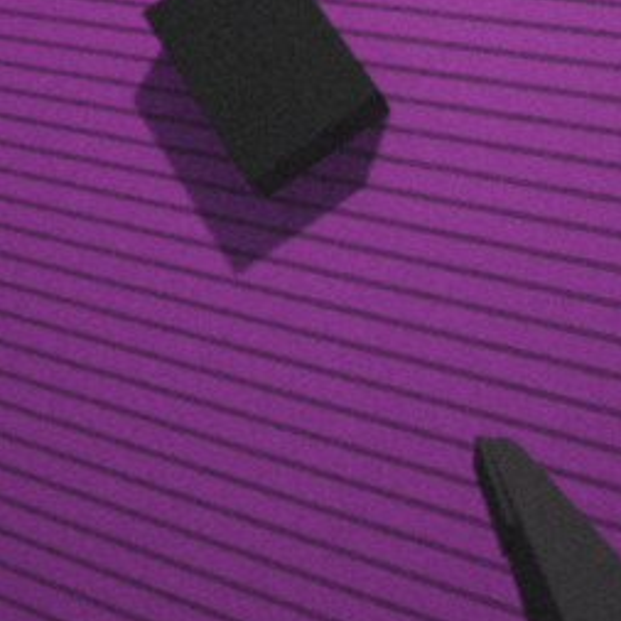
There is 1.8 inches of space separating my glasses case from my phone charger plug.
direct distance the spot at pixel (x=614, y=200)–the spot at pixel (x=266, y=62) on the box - 5.8 inches
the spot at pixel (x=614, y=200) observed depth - 11.7 inches
